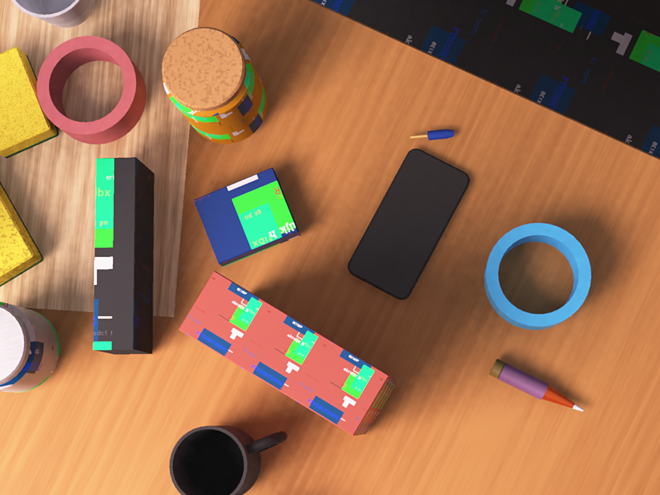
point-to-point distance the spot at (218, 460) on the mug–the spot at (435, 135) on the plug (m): 0.39
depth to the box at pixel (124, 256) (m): 1.27
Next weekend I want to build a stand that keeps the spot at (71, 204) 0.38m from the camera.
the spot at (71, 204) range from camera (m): 1.37
